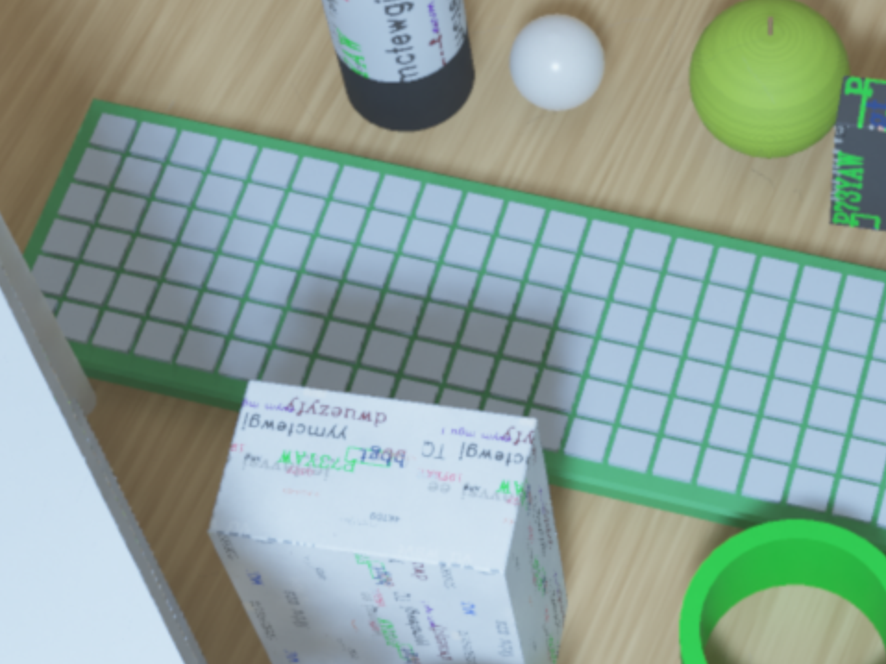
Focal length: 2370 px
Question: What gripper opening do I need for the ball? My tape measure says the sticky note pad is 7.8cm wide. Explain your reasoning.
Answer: Depth ≈ 105.4 cm
Opposite edges: (523, 29), (588, 94)
Apparent span = sqrt((588 - 523)^2 + (94 - 29)^2) = 92 px
Physical span = depth * apparent span / focal length = 105.4 * 92 / 2370 = 4.1 cm
